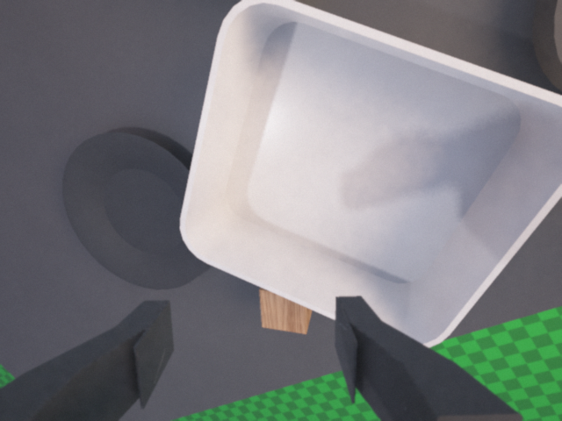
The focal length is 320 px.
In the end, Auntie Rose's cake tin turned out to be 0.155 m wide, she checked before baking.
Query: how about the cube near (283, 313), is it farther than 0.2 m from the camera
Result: Yes.
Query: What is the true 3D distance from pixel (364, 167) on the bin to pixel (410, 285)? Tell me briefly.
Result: Somewhere around 0.1 m.
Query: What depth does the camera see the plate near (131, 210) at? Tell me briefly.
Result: 0.295 m, roughly.
